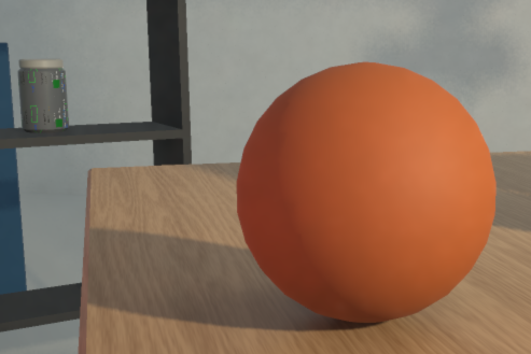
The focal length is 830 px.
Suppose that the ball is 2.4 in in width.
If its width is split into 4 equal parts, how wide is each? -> 0.6 in
